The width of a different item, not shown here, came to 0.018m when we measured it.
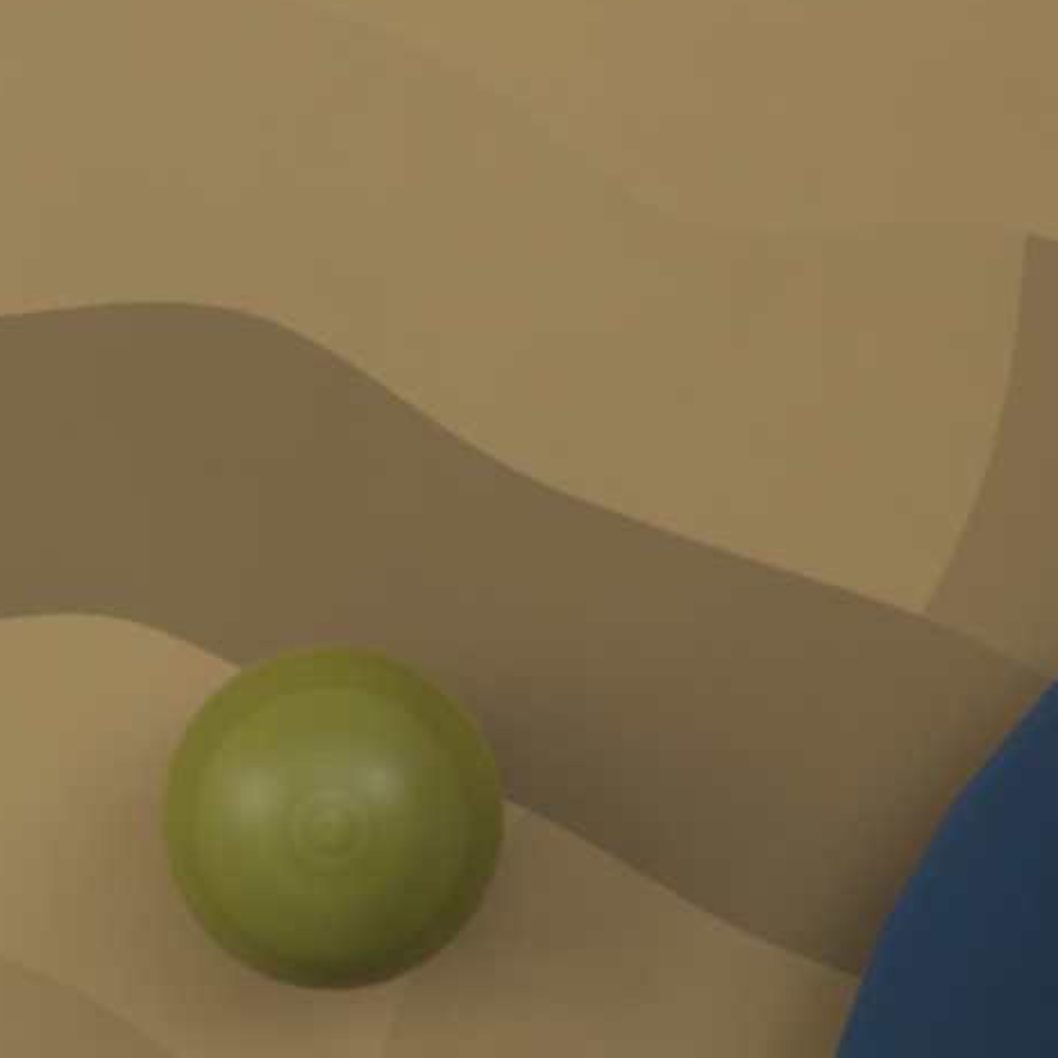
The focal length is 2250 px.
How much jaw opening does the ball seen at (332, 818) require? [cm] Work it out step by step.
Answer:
Distance from the camera ≈ 22.8 cm
Edges: (162, 817), (502, 817)
Apparent span = 502 - 162 = 340 px
Actual span = distance from the camera * apparent span / focal length = 22.8 * 340 / 2250 = 3.4 cm
